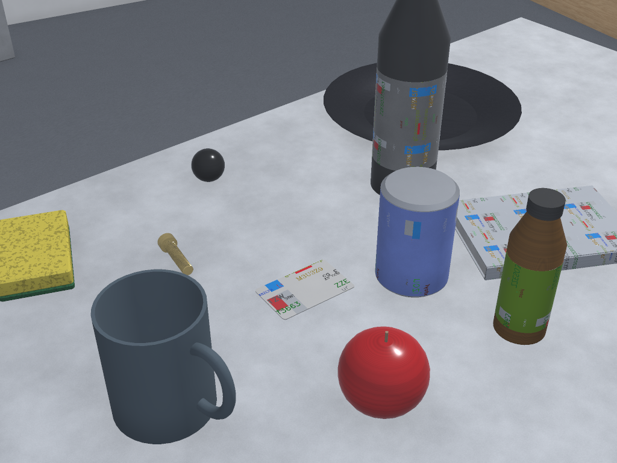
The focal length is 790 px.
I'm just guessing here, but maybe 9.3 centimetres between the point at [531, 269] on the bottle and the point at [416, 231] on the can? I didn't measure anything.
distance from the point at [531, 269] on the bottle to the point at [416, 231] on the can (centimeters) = 11
